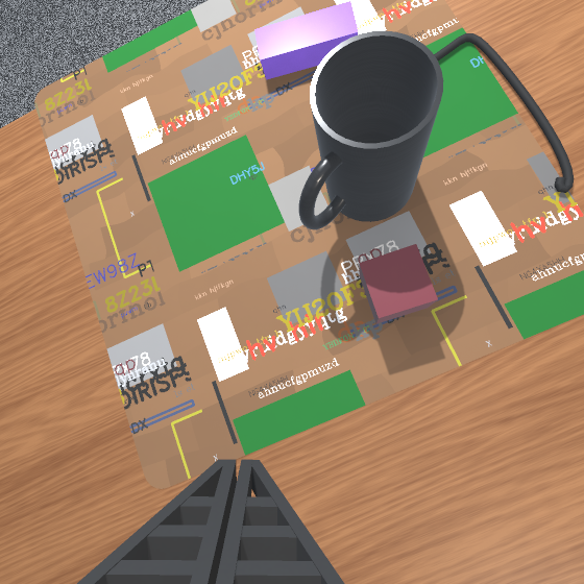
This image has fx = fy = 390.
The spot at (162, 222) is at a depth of 34.2cm.
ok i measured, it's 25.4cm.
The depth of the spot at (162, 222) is 25.4cm.
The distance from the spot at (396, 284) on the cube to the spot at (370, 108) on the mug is 9.4cm.
